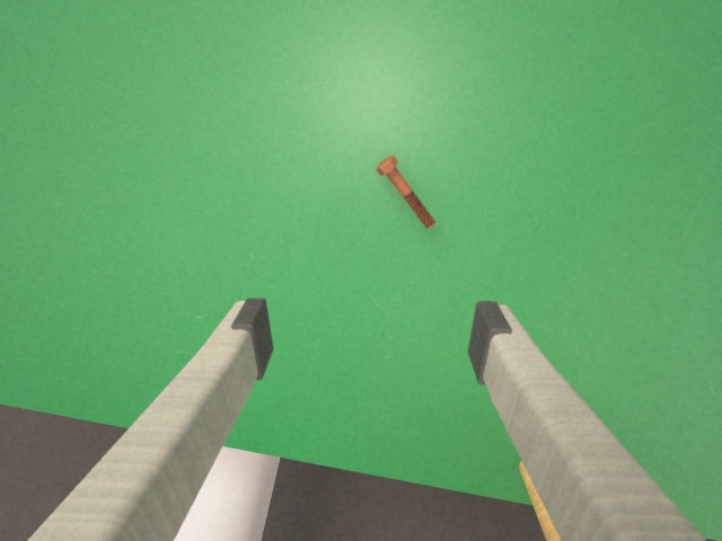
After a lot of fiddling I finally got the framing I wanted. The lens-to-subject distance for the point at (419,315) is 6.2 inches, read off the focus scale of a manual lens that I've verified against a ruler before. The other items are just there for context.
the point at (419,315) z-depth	6.2 inches
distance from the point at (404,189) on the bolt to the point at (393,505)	19.3 inches
